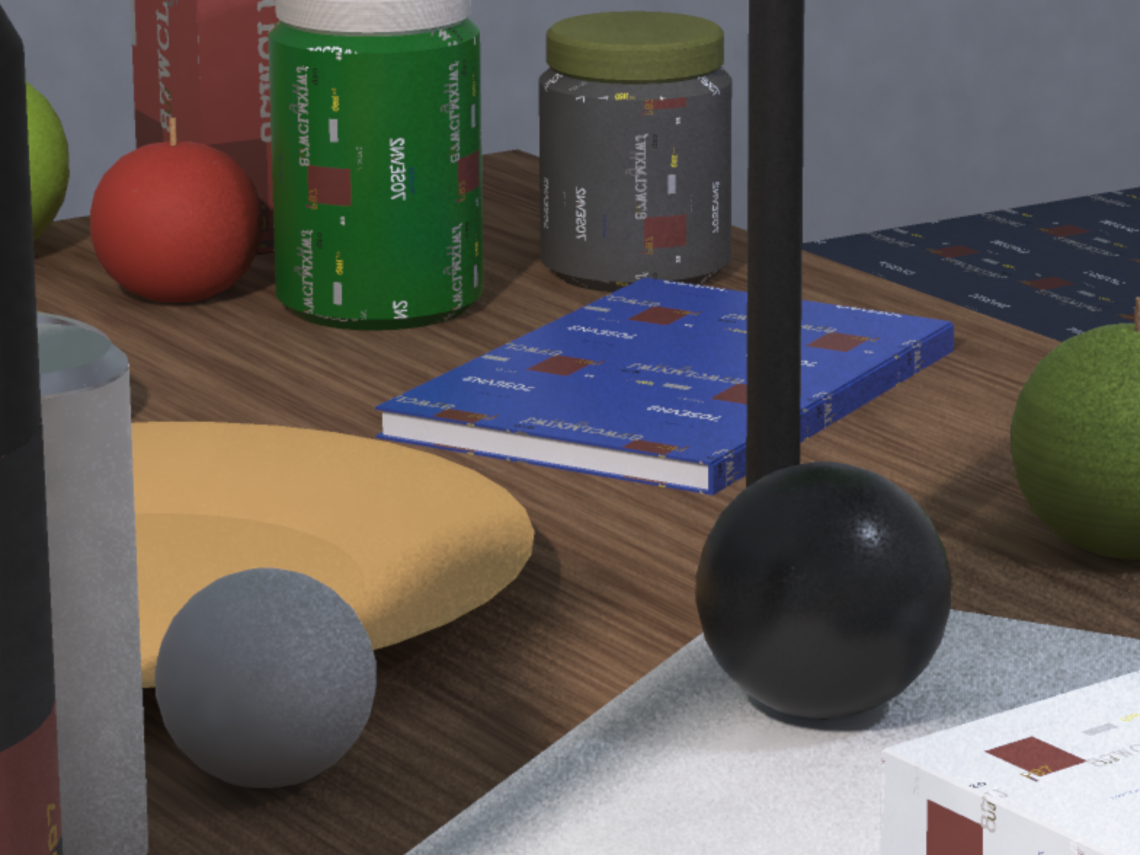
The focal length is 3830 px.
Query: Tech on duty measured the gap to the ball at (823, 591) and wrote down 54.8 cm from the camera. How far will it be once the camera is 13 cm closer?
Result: 41.8 cm
